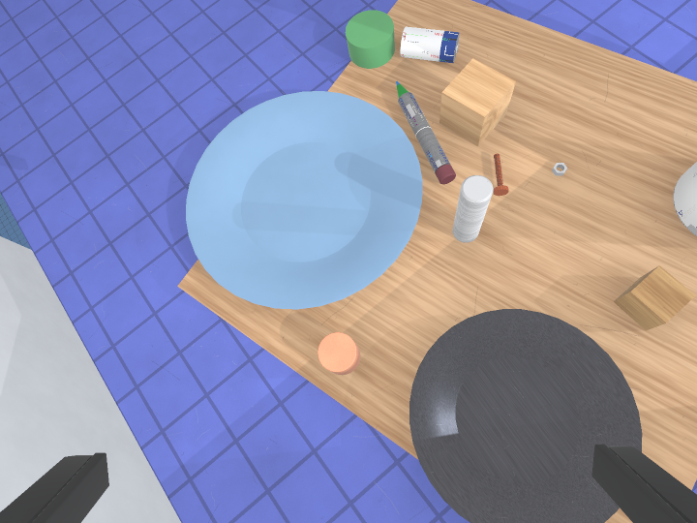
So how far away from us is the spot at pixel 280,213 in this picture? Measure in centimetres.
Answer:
The camera depth at the spot at pixel 280,213 is 39.5 cm.
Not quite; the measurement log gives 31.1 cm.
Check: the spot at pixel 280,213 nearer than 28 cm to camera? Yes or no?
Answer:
No
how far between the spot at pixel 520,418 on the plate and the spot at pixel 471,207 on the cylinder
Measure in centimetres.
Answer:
Between the spot at pixel 520,418 on the plate and the spot at pixel 471,207 on the cylinder, the distance is 11.9 cm.
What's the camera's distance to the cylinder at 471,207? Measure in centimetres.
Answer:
The range from the camera to the cylinder at 471,207 is 24.1 cm.
